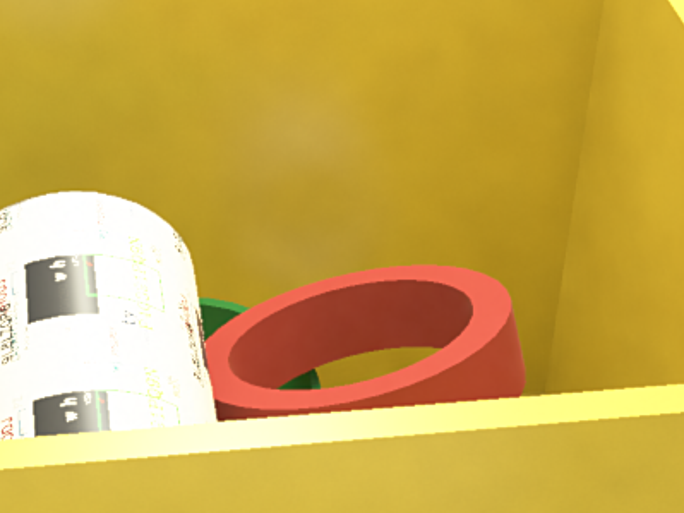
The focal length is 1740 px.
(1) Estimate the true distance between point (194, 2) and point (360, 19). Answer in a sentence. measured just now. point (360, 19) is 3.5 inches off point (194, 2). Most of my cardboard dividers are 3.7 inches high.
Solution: The answer is 3.5 inches.
